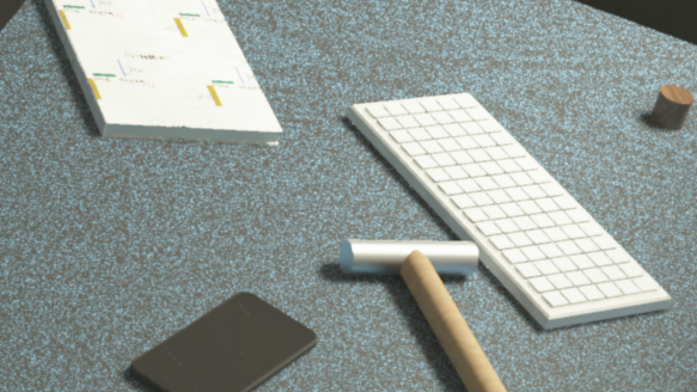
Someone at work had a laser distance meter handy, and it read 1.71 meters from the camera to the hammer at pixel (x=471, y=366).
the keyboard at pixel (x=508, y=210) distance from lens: 1.89 meters
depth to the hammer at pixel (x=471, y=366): 1.71 meters
